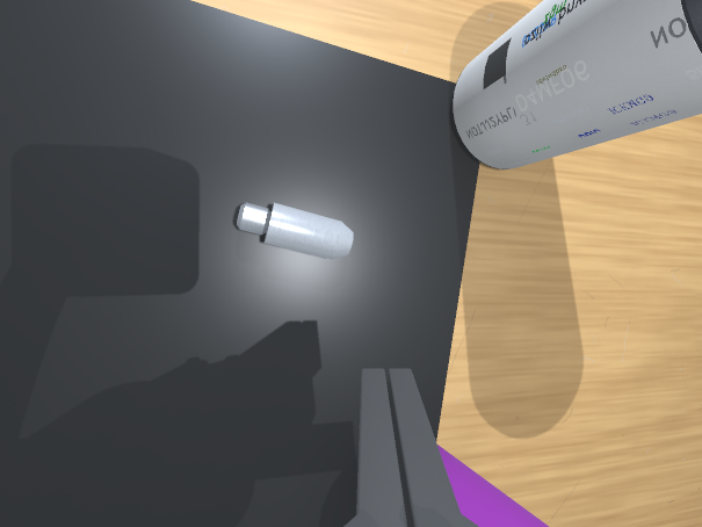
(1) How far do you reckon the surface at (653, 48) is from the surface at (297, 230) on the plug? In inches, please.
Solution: 5.4 inches
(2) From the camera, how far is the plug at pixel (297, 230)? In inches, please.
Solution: 6.8 inches
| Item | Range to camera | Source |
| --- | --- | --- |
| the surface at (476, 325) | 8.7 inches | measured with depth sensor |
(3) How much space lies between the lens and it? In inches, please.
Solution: 8.7 inches
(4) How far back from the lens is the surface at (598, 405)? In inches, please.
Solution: 9.8 inches
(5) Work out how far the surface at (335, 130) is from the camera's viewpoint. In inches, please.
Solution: 7.6 inches
